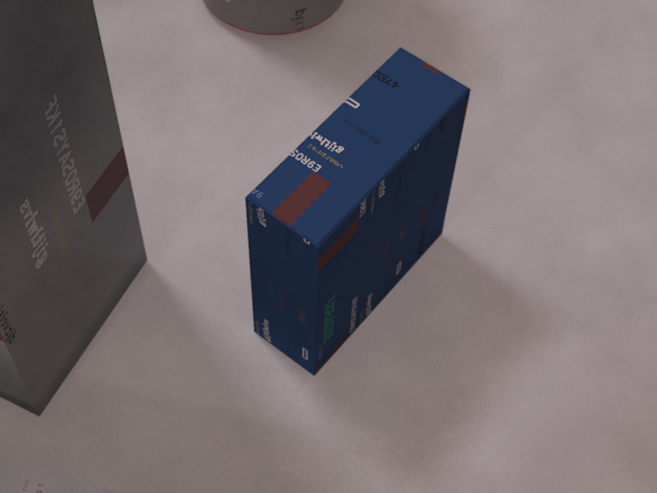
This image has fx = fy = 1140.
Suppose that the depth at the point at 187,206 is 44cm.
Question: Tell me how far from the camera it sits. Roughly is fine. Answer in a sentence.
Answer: The range from the camera to the point at 187,206 is 44cm.

